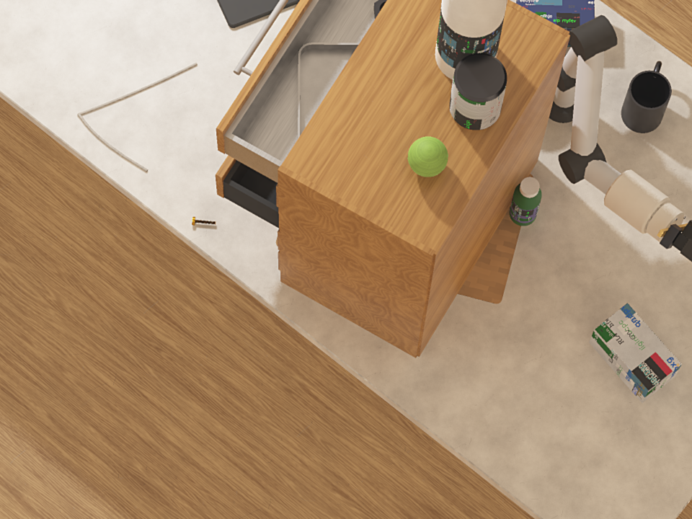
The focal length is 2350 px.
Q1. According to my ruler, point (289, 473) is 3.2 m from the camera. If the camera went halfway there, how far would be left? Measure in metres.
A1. It works out to 1.6 m.

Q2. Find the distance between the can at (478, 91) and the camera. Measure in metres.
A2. Seen from the camera, the can at (478, 91) lies at a depth of 2.4 m.

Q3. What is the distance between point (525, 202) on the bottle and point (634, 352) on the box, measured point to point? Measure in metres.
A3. The straight-line distance between point (525, 202) on the bottle and point (634, 352) on the box is 0.2 m.

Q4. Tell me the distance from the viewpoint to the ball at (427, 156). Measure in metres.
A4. The scene depth at the ball at (427, 156) is 2.4 m.

